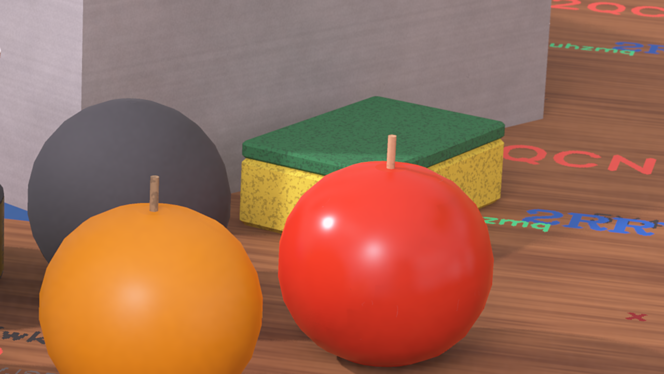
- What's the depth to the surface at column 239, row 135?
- 37.6 inches.
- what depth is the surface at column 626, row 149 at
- 41.2 inches.
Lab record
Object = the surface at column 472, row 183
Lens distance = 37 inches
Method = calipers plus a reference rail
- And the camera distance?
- 37 inches.
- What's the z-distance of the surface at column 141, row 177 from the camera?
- 31.3 inches.
